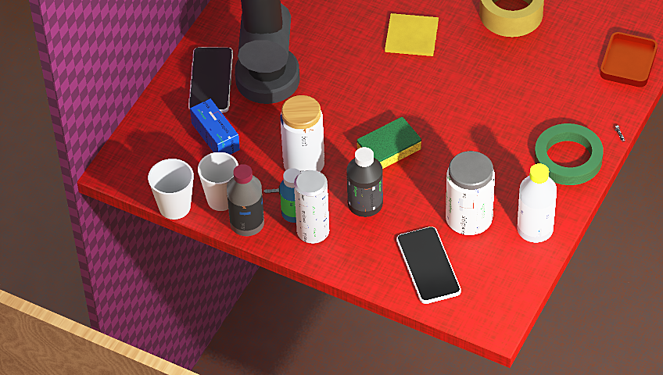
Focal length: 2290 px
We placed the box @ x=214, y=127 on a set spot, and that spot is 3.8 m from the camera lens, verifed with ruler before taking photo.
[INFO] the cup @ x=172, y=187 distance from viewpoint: 3.8 m
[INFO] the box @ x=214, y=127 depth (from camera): 3.8 m
